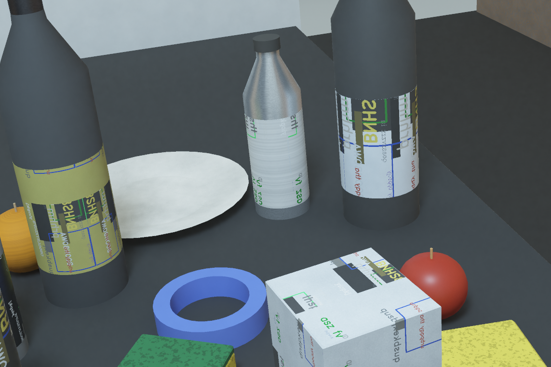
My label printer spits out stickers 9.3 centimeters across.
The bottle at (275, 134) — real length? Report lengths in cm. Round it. 22 centimeters
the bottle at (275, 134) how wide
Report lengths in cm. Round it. 7 centimeters
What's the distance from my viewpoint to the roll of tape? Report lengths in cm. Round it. 80 centimeters
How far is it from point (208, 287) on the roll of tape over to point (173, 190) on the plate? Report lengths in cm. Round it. 26 centimeters
